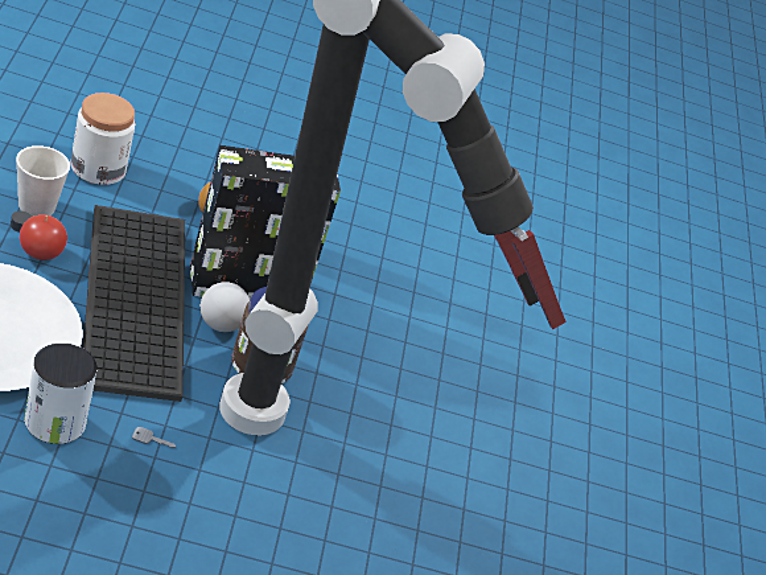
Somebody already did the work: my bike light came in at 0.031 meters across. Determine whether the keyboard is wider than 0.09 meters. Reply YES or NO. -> YES
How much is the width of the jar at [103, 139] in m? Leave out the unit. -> 0.08
